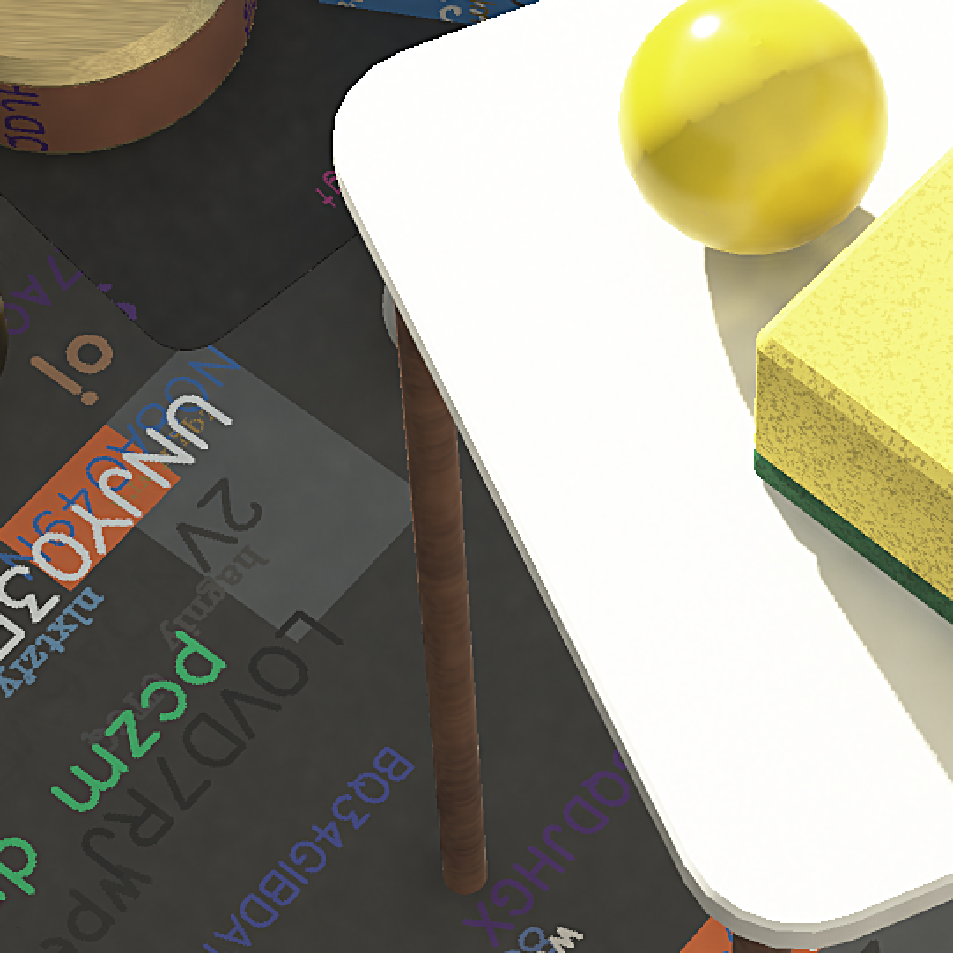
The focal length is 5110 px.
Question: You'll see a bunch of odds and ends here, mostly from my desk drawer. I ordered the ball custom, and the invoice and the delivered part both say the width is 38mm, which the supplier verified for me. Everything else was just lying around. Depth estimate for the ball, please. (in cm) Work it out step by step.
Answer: Real span ~ 3.8 cm (from the question)
Edges: (657, 23), (848, 214)
Span in pixels = sqrt((848 - 657)**2 + (214 - 23)**2) = 270 px
Distance from the camera = focal length * real span / span in pixels = 5110 * 3.8 / 270 = 71.9 cm
